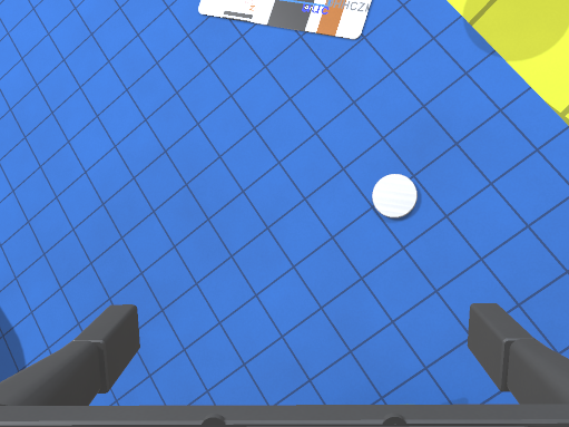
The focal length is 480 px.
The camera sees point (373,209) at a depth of 201 mm.
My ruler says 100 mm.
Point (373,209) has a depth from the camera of 100 mm.
